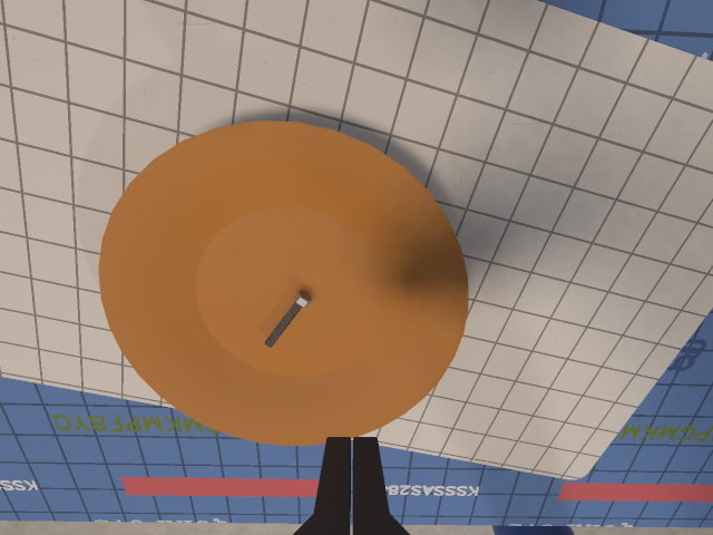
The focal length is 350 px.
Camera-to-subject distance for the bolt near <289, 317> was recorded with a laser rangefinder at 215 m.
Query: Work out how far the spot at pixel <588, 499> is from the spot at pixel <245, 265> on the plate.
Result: 349 mm.
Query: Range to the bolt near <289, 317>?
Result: Roughly 215 mm. The 215 m figure must have the wrong number or unit.
